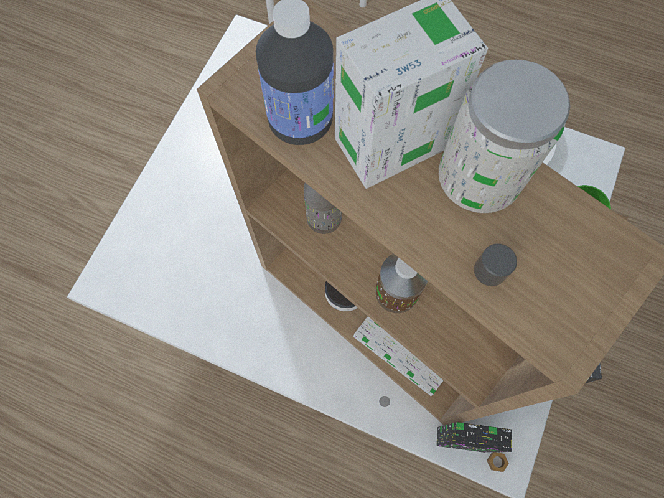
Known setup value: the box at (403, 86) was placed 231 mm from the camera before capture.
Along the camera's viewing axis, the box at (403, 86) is 231 mm out.
